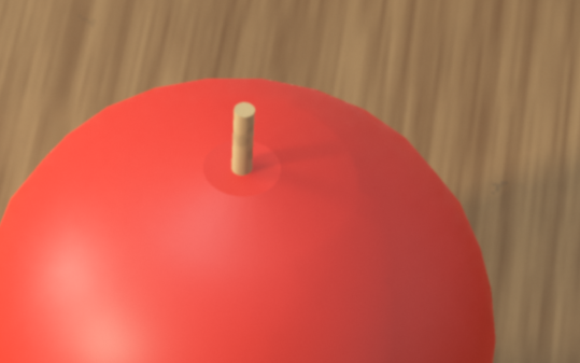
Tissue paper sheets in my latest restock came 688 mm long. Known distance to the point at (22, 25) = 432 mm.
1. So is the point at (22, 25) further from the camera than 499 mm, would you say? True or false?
False.
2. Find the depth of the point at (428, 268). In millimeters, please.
351 mm.
